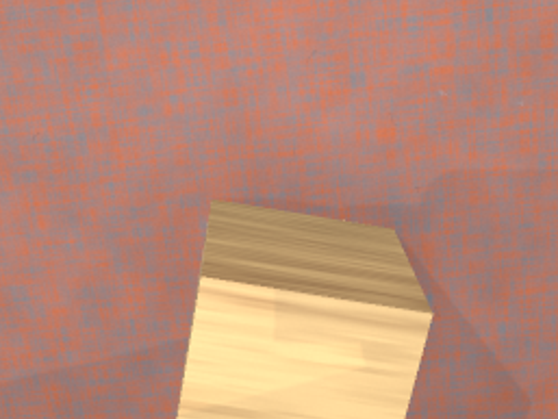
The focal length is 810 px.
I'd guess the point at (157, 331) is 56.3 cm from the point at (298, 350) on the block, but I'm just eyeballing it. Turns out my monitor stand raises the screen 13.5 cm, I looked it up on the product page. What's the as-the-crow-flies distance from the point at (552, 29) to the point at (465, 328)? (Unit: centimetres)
9.9 cm.

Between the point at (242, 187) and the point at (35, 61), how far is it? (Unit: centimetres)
7.3 cm.

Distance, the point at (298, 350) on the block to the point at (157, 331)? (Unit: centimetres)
7.7 cm.

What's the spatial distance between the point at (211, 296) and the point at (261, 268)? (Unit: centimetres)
1.7 cm.

